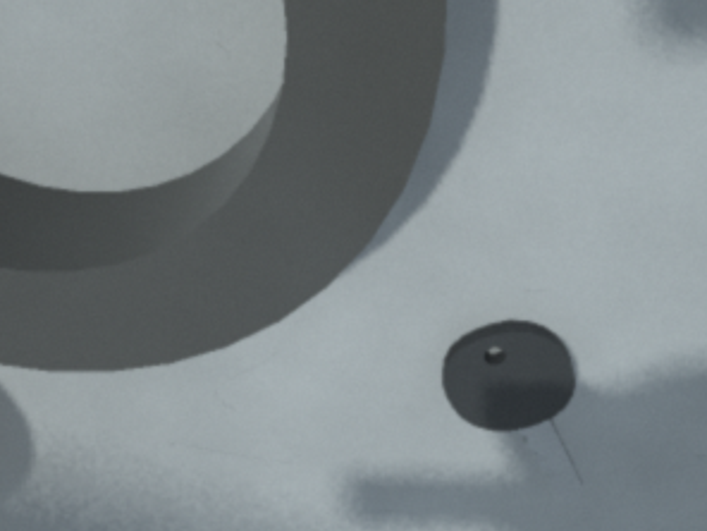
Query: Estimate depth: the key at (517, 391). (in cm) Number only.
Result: 16.3
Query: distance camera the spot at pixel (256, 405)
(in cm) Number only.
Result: 17.4
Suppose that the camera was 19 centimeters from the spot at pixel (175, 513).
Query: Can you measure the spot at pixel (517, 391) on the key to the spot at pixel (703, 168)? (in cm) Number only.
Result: 5.2
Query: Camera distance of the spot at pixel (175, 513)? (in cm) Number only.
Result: 19
